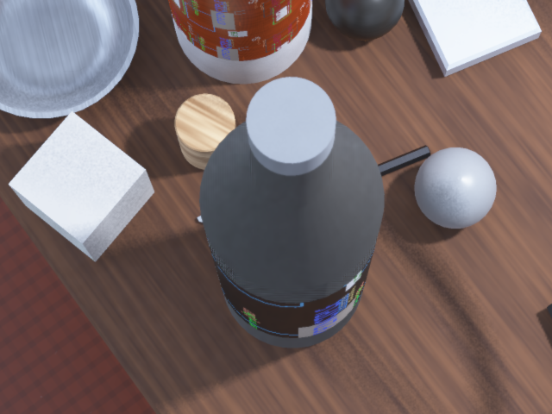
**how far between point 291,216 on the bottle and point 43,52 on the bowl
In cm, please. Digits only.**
30.2

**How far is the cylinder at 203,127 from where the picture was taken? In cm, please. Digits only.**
76.5

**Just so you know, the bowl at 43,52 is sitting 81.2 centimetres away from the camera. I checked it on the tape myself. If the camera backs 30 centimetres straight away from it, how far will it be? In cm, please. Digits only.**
111.2

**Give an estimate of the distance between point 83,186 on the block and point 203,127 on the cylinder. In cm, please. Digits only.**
6.9

